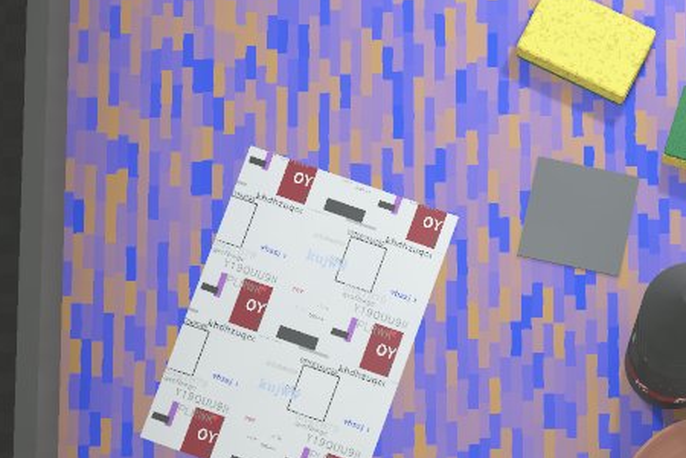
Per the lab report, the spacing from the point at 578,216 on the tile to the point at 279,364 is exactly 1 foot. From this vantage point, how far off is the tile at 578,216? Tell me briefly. Depth: 8 feet.
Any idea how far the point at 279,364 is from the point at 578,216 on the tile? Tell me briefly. Using the given value, 1 foot.
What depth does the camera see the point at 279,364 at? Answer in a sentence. The depth is 8 feet.
